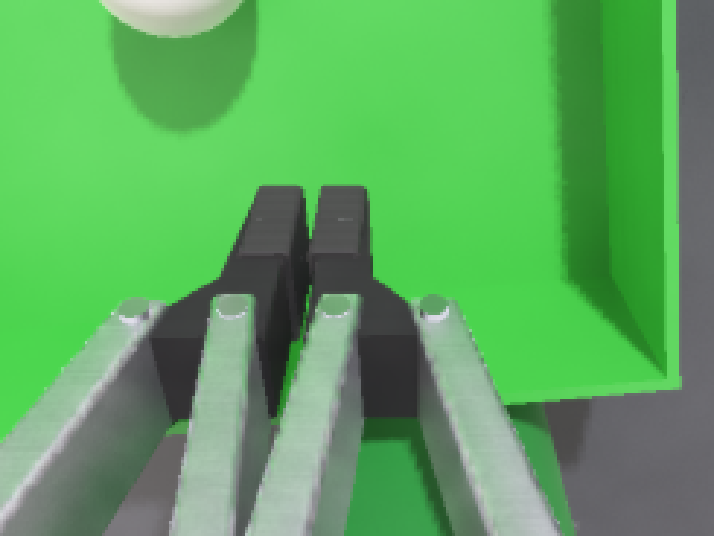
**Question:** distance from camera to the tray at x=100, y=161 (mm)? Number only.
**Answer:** 188

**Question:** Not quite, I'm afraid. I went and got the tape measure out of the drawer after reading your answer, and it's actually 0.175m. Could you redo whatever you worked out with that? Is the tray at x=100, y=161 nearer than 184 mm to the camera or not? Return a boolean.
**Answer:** True

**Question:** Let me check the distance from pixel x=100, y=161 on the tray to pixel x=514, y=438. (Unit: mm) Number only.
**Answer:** 116

